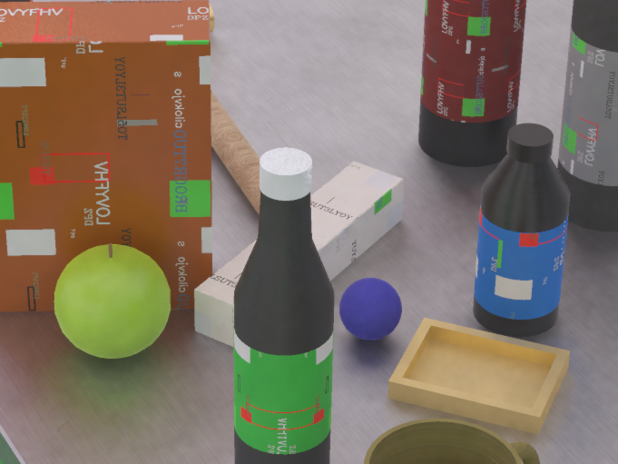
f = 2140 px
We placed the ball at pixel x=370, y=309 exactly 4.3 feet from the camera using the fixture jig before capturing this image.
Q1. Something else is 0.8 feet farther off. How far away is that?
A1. 5.1 feet.

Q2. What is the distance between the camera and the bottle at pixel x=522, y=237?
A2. Approximately 4.3 feet.

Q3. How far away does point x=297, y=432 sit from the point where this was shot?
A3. Approximately 3.9 feet.

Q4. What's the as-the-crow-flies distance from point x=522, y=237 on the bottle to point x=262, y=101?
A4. Approximately 1.1 feet.

